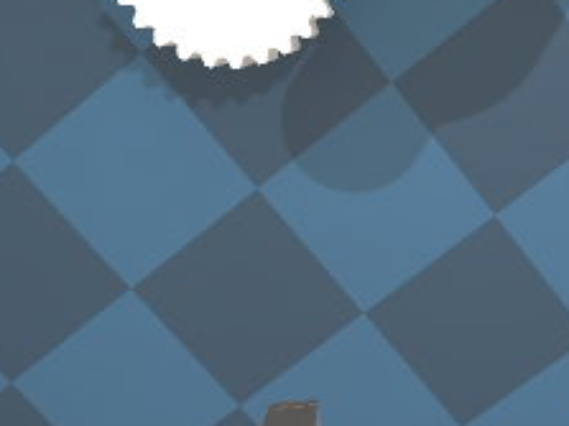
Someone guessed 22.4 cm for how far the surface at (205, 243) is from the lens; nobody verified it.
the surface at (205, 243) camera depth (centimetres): 20.1
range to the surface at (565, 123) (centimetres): 18
